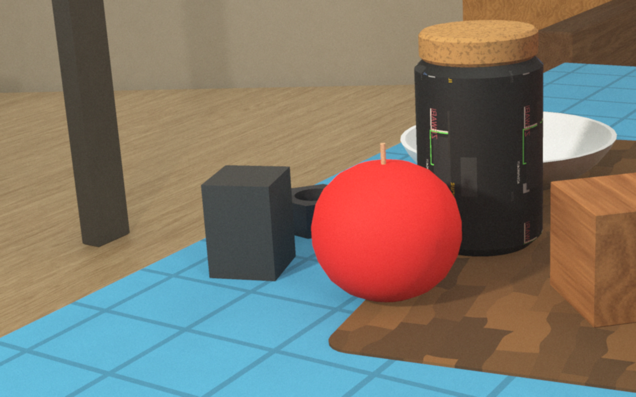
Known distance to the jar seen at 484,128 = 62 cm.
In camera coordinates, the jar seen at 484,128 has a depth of 62 cm.
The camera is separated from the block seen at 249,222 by 63 cm.
